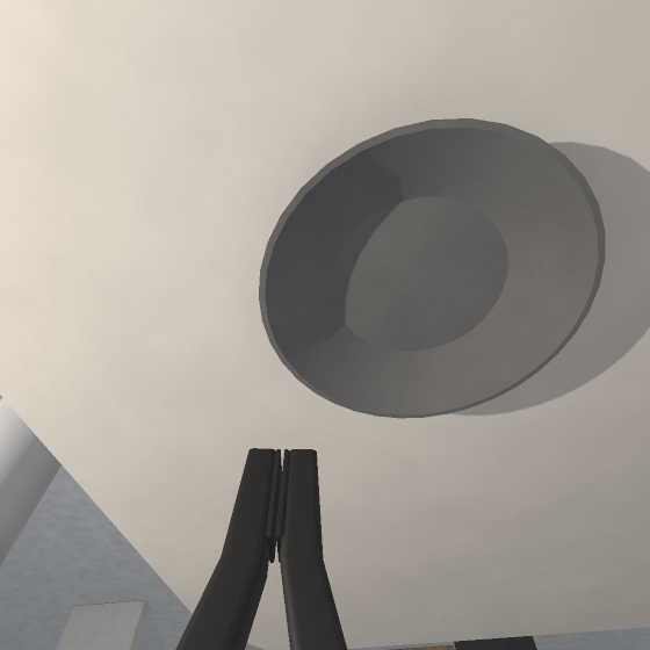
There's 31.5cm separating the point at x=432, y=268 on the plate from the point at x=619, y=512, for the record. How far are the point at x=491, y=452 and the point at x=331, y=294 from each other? 18.7cm
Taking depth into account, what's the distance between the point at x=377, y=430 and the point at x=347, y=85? 21.6cm
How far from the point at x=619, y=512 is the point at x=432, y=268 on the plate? 31.5cm
